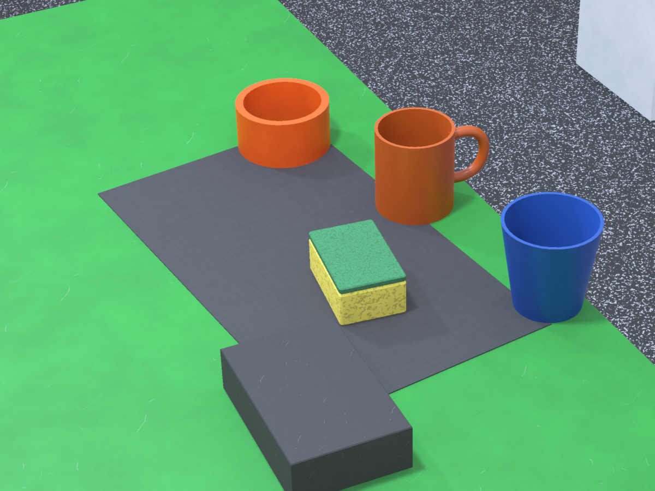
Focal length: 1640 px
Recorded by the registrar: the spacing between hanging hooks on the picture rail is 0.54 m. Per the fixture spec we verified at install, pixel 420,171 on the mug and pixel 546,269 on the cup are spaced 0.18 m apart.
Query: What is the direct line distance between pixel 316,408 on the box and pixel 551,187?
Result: 1.57 m
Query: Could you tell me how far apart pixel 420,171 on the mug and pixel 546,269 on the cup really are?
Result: 0.18 m
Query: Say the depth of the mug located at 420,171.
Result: 1.42 m
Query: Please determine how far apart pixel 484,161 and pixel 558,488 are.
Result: 0.39 m
